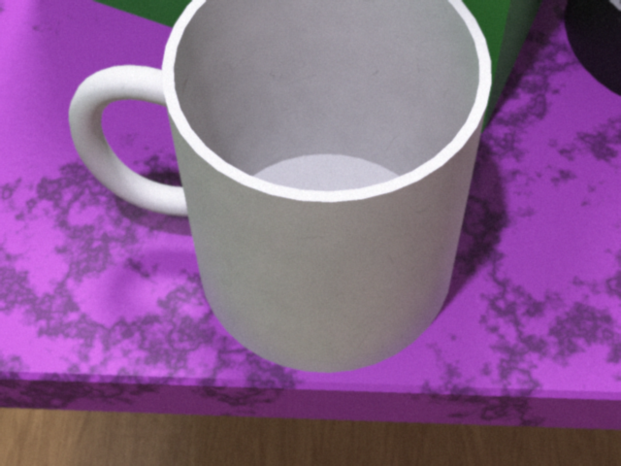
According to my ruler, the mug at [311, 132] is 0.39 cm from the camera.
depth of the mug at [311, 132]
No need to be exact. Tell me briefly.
That 0.39 cm doesn't fit this picture. I'd estimate 0.39 meters.
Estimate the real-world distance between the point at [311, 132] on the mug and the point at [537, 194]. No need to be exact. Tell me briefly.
0.09 meters or so.
